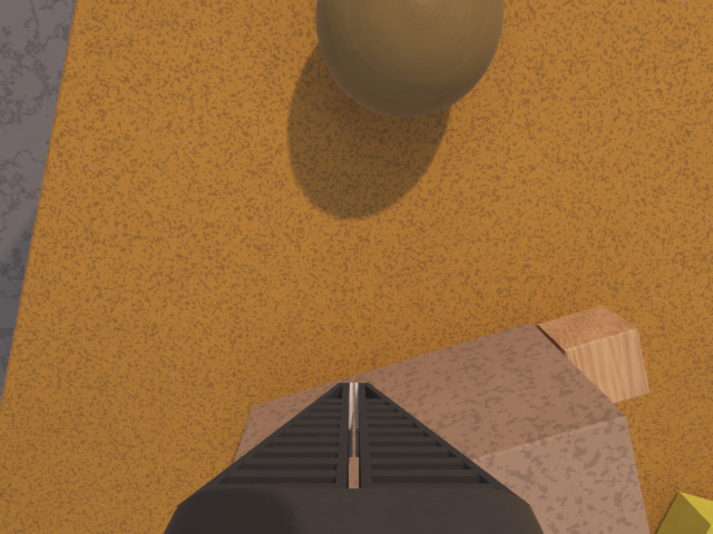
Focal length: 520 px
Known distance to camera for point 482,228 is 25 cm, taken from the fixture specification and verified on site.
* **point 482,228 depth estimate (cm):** 25
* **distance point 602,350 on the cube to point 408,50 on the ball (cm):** 16
